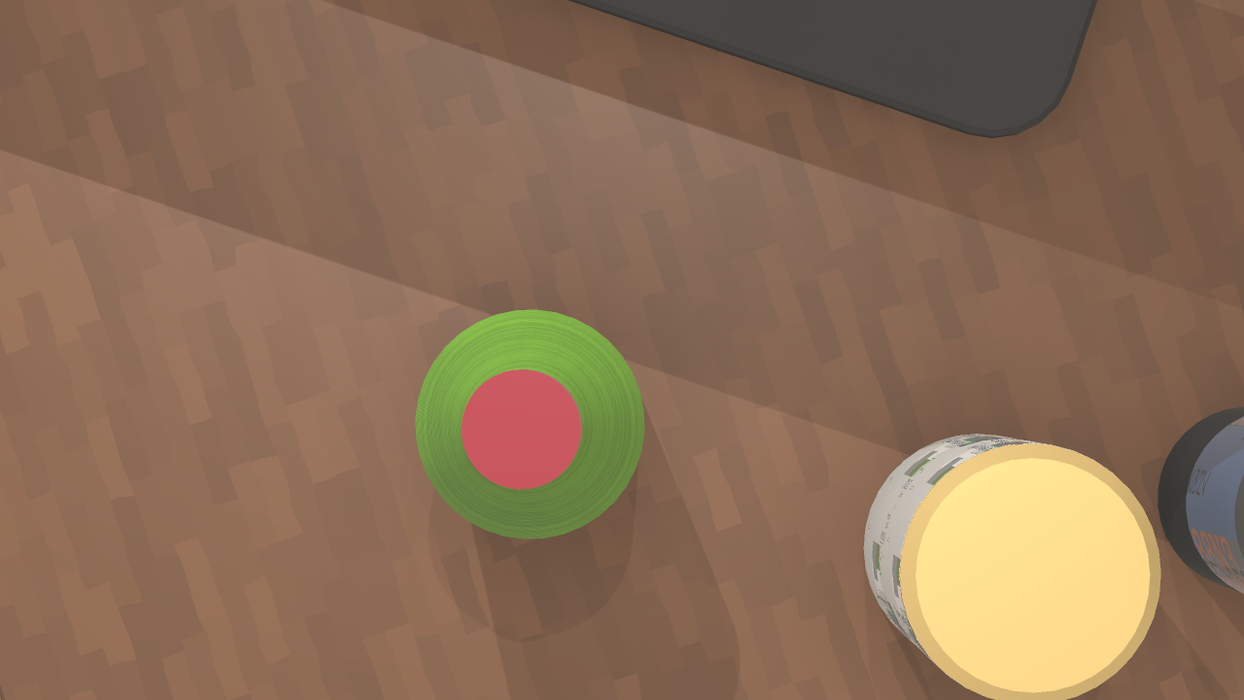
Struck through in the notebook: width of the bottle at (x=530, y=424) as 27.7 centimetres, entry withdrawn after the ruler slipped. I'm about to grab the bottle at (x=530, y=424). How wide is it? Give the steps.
Distance: about 64.9 cm
Edge pixels: (427, 373), (632, 475)
Size in the image = sqrt((632 - 427)^2 + (475 - 373)^2) = 229 px
Focal length: about 2390 px
True size = distance * size in the image / focal length = 64.9 * 229 / 2390 = 6.2 cm
